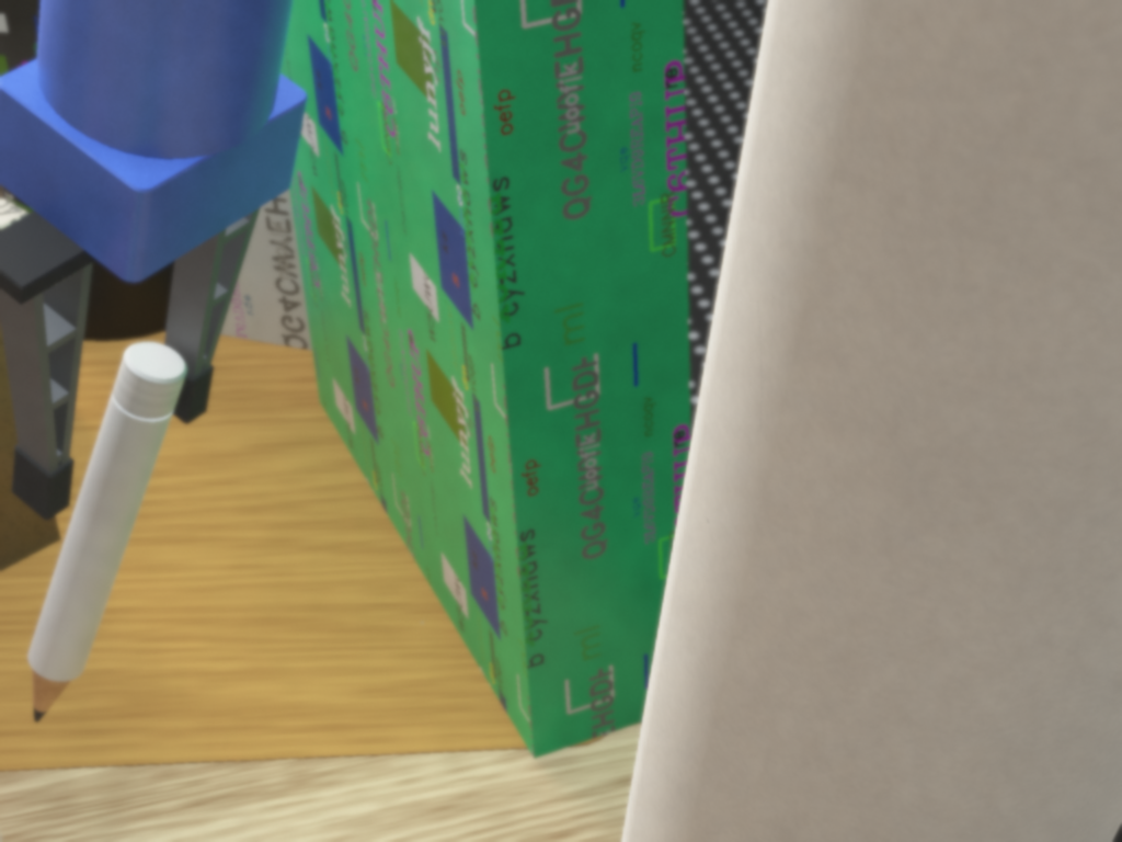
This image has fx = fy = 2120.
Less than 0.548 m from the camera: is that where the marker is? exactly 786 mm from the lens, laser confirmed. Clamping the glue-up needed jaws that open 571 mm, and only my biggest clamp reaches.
no

